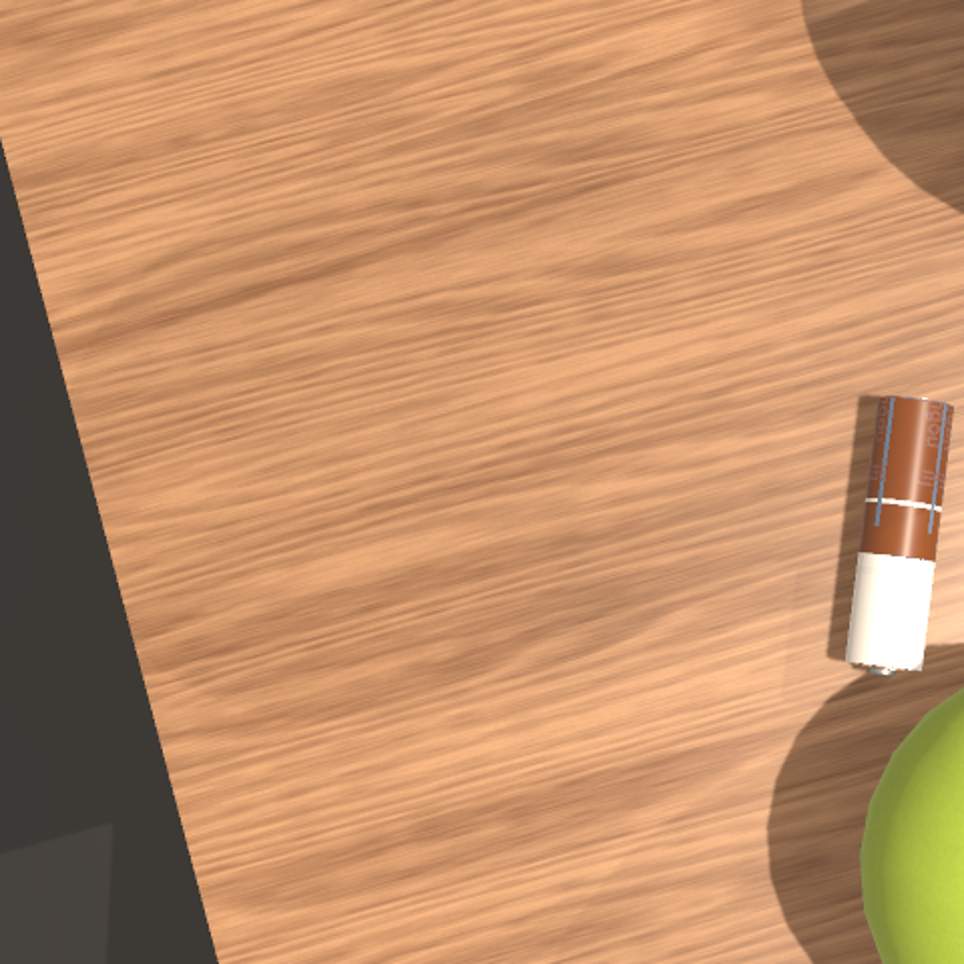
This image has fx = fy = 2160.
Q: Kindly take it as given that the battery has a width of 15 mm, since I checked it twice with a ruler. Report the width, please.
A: 15 mm
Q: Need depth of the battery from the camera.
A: roughly 435 mm
